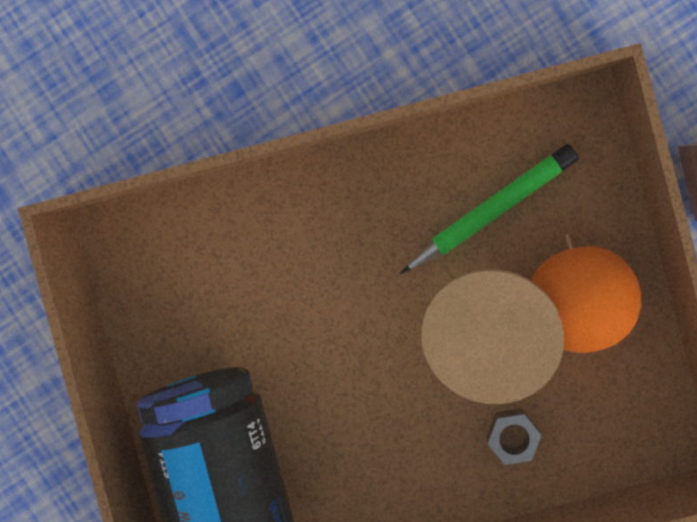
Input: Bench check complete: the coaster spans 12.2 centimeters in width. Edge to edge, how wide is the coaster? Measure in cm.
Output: 12.2 centimetres
